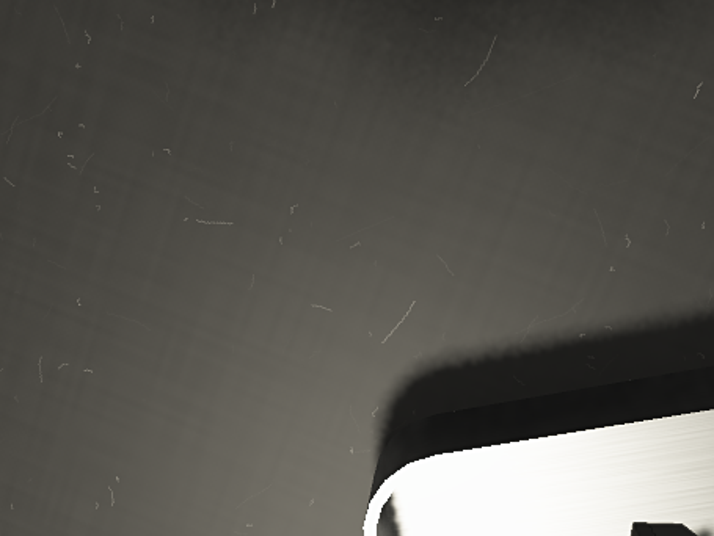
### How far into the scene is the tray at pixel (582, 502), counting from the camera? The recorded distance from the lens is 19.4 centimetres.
19.4 centimetres

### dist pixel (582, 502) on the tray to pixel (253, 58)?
about 14.7 centimetres

